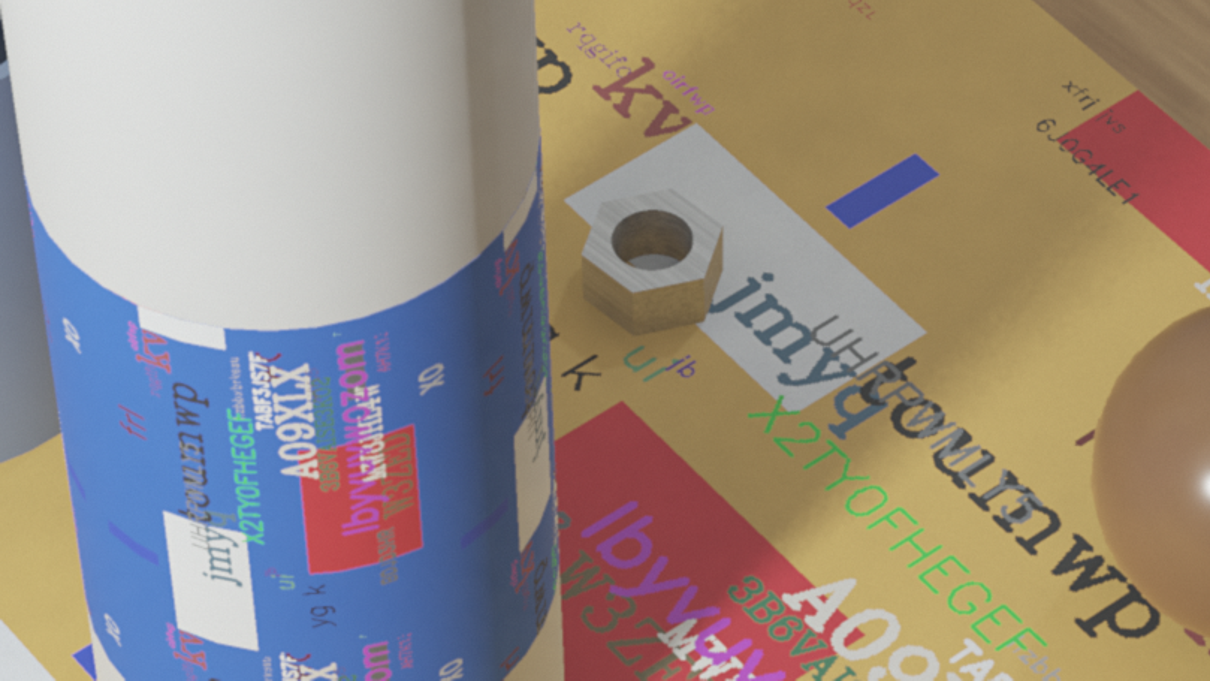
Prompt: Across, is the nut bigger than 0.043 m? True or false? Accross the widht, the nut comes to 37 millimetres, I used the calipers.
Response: false

